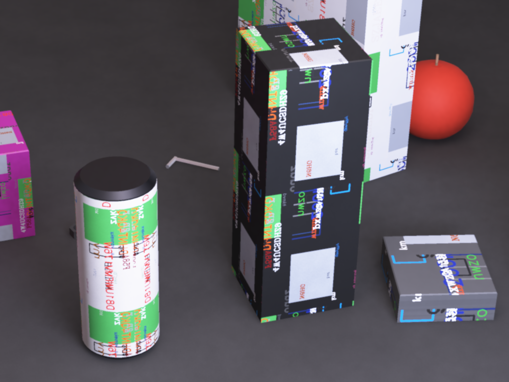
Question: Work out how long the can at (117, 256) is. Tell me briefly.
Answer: About 13.9 cm, I think.

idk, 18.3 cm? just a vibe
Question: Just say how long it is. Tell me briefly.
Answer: It comes to about 13.9 cm.

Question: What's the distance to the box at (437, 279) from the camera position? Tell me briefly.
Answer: It's 94 cm away.

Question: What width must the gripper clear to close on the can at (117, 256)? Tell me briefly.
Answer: That'd be about 5.2 cm.

